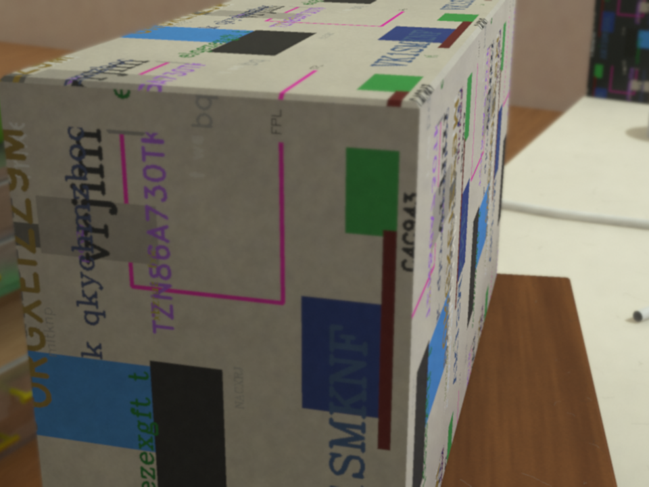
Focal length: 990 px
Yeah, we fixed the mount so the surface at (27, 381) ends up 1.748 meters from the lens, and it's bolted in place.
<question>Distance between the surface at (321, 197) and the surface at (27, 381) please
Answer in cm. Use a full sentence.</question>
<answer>Taking depth into account, the surface at (321, 197) and the surface at (27, 381) are 165.6 centimetres apart.</answer>
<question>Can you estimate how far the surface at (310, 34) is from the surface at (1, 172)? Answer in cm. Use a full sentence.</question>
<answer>Taking depth into account, the surface at (1, 172) and the surface at (310, 34) are 177.8 centimetres apart.</answer>
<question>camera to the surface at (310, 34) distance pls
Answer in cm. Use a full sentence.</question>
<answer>The range from the camera to the surface at (310, 34) is 26.3 centimetres.</answer>
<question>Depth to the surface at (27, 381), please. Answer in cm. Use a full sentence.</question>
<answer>Measured from the camera, the surface at (27, 381) is 174.8 centimetres away.</answer>
